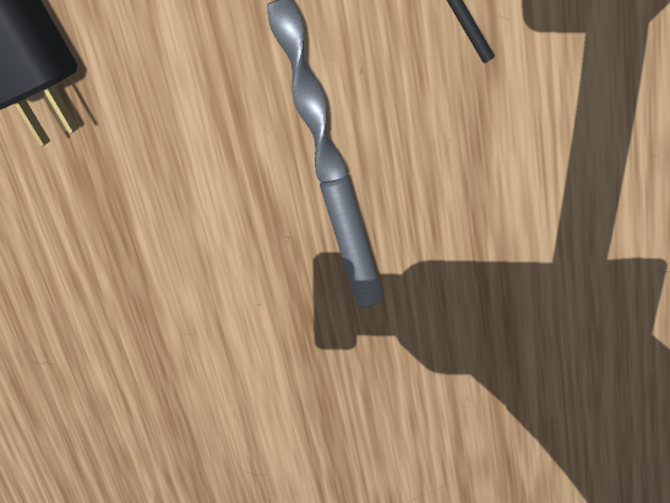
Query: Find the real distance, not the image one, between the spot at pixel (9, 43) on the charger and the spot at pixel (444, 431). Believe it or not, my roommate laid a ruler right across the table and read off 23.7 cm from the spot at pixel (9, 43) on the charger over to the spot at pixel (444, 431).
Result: 23.7 cm
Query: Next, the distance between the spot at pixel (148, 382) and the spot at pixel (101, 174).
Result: Approx. 9.8 cm
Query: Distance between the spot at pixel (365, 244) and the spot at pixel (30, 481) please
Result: Approx. 20.9 cm
